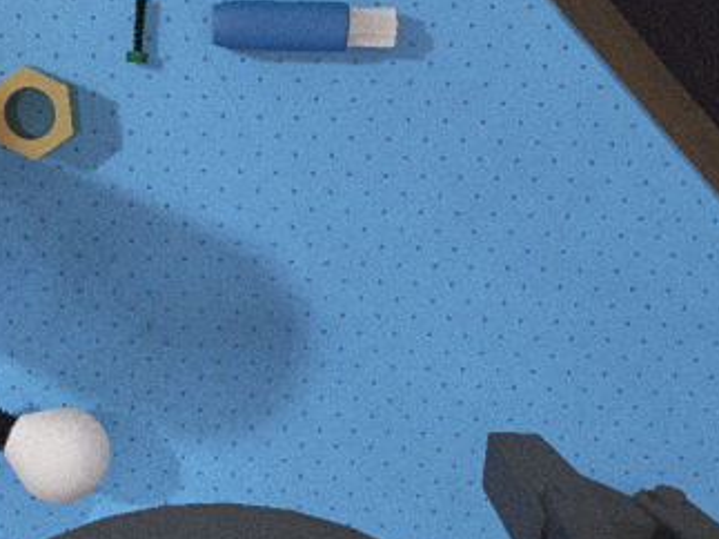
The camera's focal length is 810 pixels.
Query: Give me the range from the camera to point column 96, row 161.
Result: 25.9 cm.
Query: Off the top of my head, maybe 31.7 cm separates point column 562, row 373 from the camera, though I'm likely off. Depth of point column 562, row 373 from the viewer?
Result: 29.5 cm.
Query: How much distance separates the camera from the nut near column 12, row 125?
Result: 24.4 cm.
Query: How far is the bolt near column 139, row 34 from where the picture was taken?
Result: 24.7 cm.
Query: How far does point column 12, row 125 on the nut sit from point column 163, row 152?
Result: 4.9 cm.
